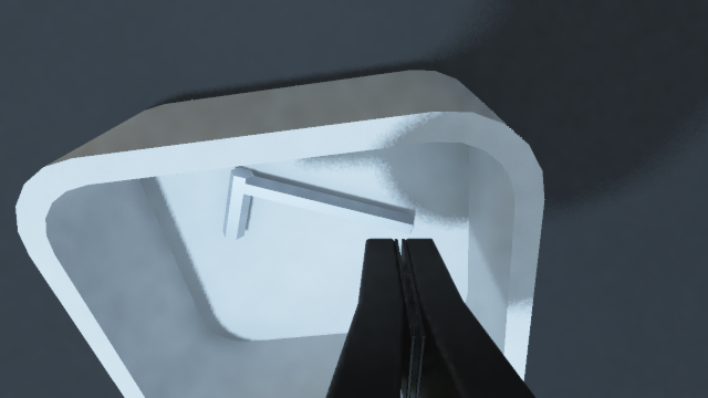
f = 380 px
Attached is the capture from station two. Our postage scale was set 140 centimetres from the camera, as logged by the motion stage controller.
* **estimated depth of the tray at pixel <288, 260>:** 16 centimetres
